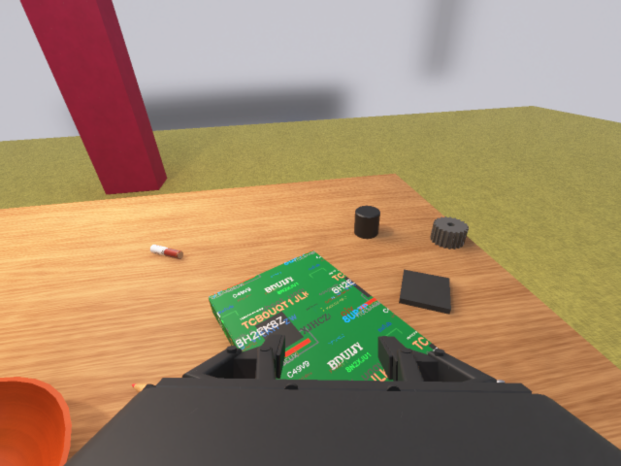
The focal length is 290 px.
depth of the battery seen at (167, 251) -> Approximately 359 mm
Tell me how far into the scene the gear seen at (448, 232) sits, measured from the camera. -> Approximately 349 mm
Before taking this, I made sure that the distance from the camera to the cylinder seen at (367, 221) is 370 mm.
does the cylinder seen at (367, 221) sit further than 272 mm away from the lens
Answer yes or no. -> Yes
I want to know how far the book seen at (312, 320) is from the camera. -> Approximately 245 mm
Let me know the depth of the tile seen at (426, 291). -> Approximately 290 mm
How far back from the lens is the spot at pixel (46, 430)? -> Approximately 183 mm
